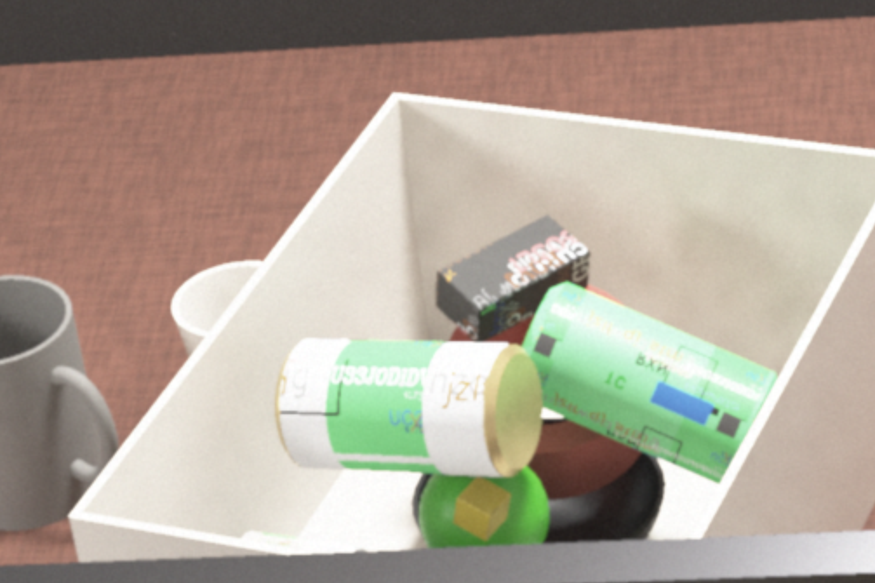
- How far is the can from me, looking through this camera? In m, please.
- 1.73 meters
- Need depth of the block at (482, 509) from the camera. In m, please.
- 1.74 meters
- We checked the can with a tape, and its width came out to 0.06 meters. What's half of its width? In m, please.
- 0.03 meters
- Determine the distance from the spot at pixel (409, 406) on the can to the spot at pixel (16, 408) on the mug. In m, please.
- 0.26 meters
